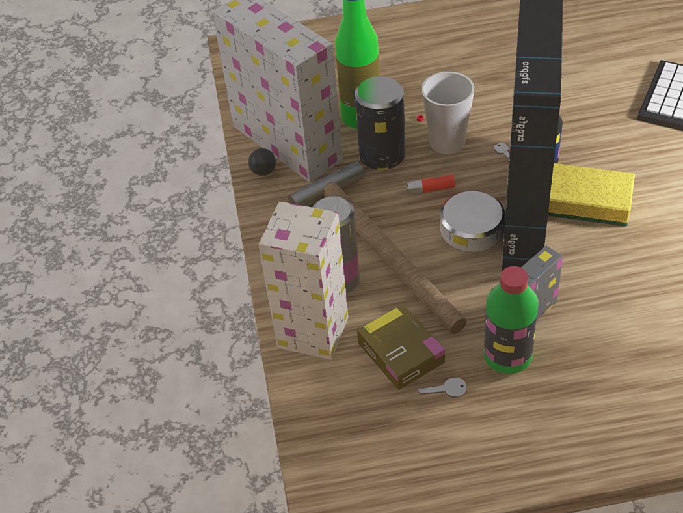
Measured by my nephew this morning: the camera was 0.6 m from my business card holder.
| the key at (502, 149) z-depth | 1.6 m |
